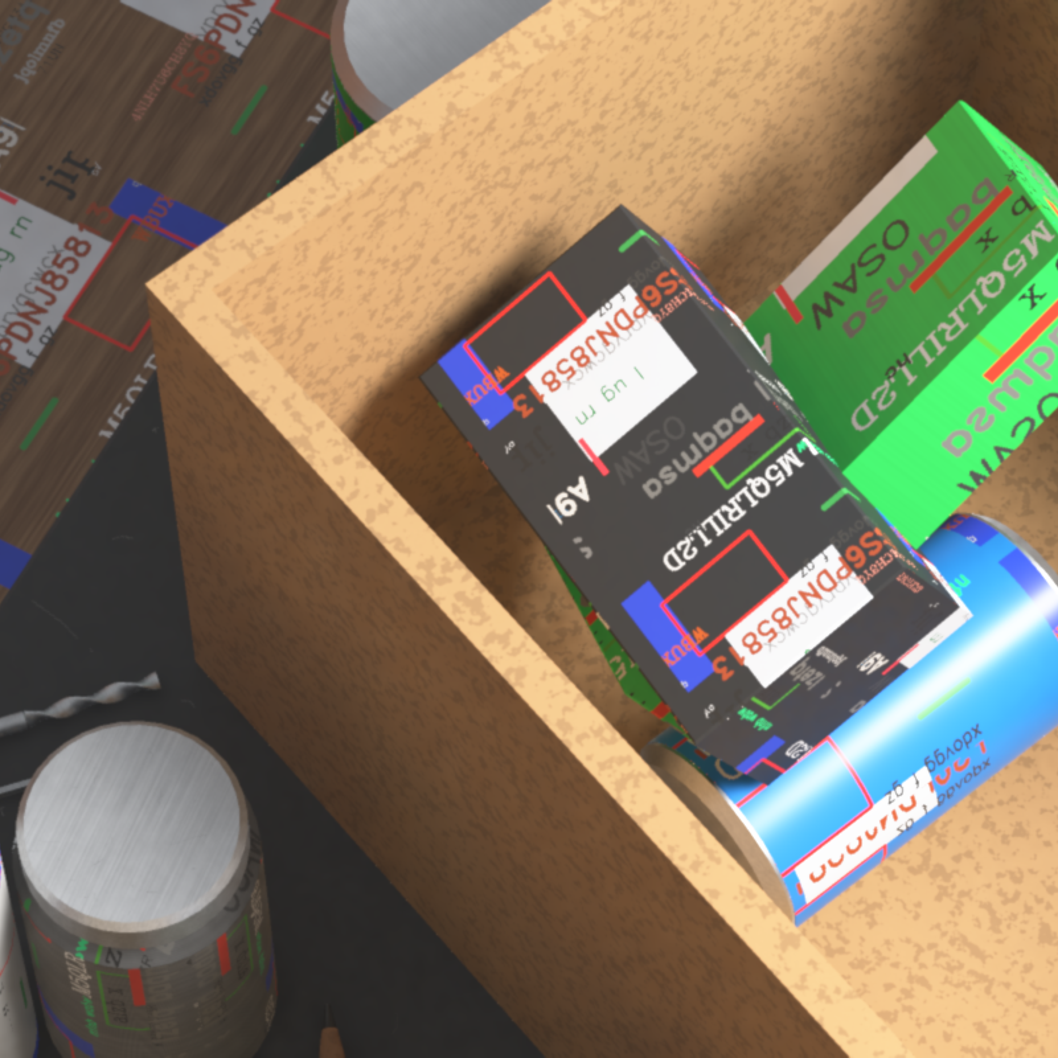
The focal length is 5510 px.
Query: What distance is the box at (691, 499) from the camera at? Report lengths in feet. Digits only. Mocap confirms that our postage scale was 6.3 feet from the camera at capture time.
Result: 4.8
